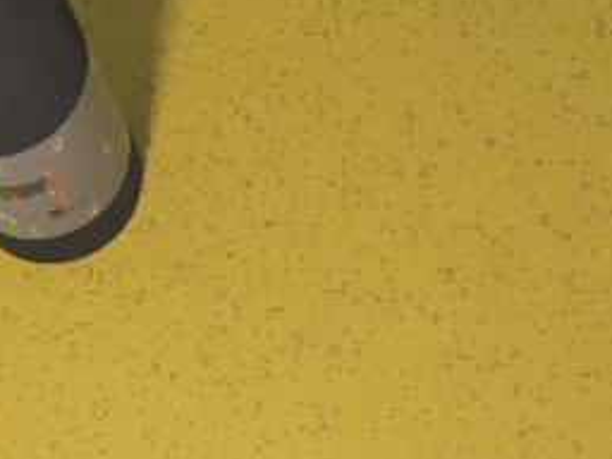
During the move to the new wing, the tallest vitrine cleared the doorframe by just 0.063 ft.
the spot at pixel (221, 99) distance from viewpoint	5.7 ft
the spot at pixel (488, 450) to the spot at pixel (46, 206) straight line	0.8 ft
